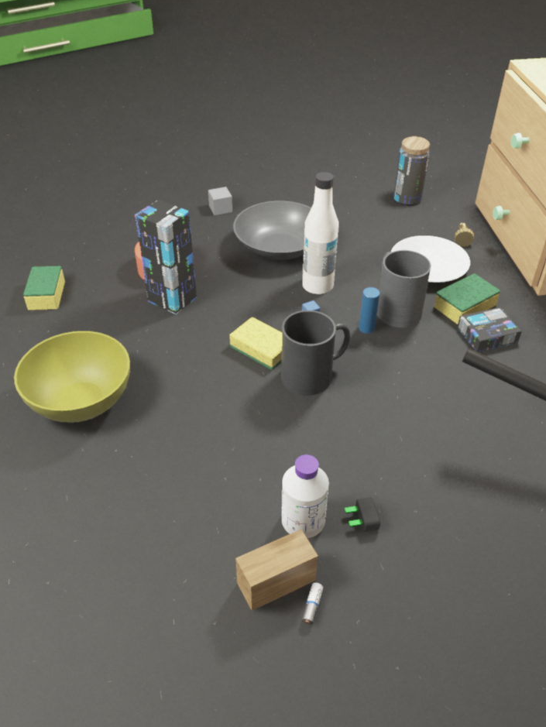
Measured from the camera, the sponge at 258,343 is 1.21 meters away.
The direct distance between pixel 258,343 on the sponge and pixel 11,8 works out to 1.58 meters.
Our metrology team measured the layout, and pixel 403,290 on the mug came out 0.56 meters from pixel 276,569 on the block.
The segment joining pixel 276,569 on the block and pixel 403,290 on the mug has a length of 0.56 meters.
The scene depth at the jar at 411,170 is 1.5 meters.
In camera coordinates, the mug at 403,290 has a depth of 1.21 meters.
